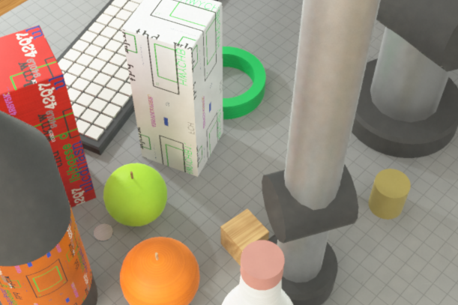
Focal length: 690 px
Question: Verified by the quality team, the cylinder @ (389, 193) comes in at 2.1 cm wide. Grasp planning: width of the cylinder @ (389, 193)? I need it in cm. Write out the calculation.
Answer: True span ≈ 2.1 cm (from the question)
There's nothing to calculate: the width is 2.1 cm.
